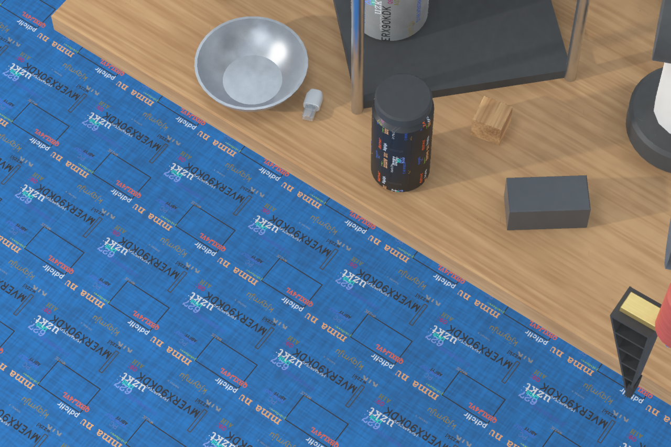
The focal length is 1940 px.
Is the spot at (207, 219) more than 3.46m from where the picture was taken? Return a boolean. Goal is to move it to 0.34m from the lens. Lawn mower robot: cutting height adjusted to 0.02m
False
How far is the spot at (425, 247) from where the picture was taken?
2.01m
